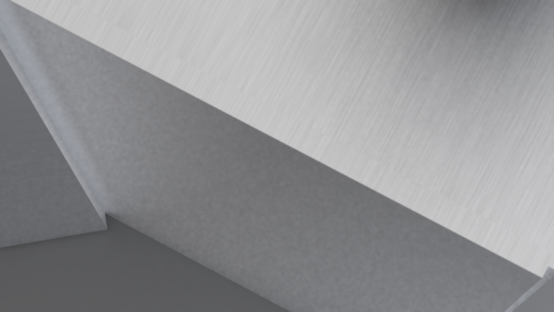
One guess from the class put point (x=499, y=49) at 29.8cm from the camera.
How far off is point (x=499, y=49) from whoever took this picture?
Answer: 55.1cm
